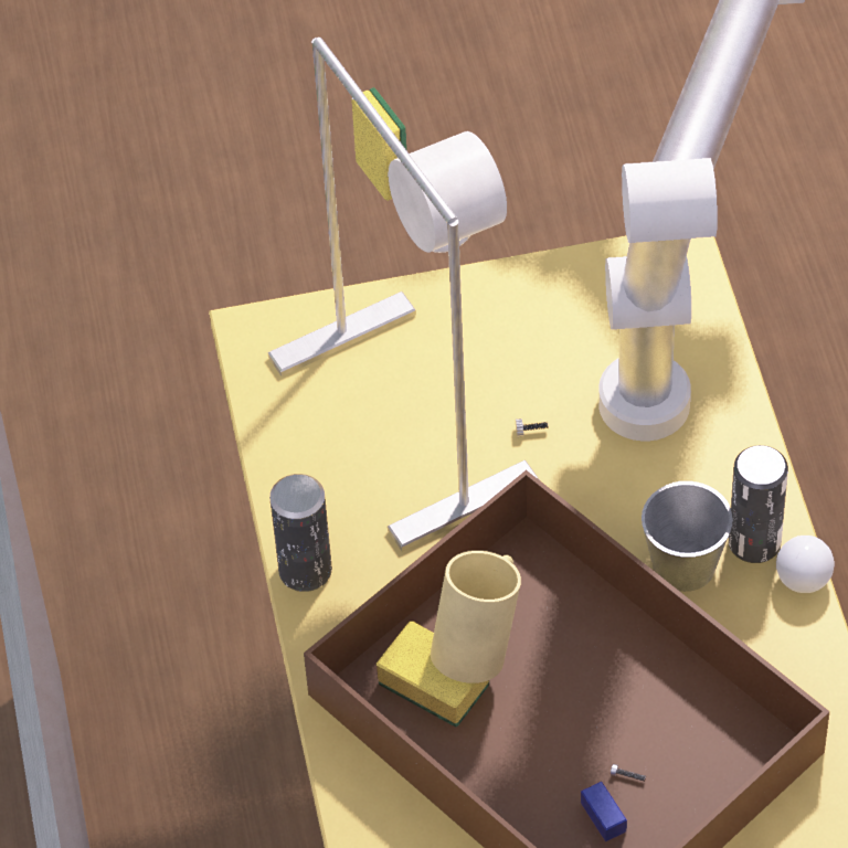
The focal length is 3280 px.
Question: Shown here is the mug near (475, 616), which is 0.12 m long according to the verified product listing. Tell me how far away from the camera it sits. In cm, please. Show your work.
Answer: True size = 12.0 cm (as stated)
Endpoints: (462, 681), (488, 553)
Size in pixels = √((488 − 462)² + (681 − 553)²) = 131 px
Depth = focal length × true size / size in pixels = 3280 × 12.0 / 131 = 300.5 cm
